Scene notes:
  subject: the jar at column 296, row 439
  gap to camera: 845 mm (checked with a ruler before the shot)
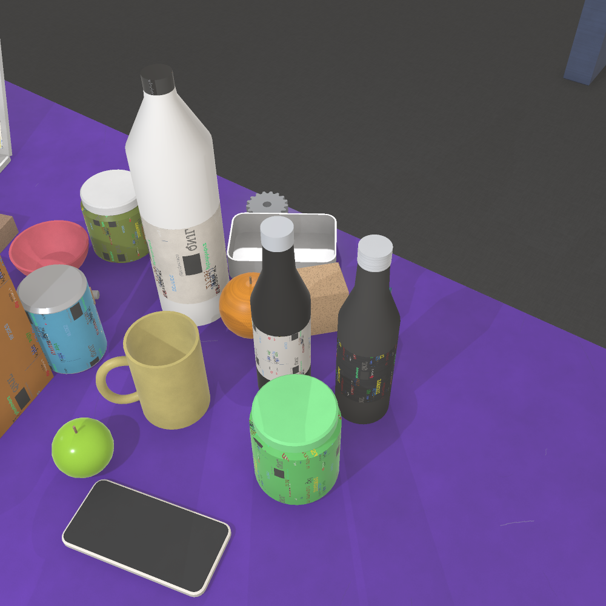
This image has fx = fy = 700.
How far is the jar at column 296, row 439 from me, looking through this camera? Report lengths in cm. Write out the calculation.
Distance: about 84.5 cm (your figure)
Answer: 84.5 cm
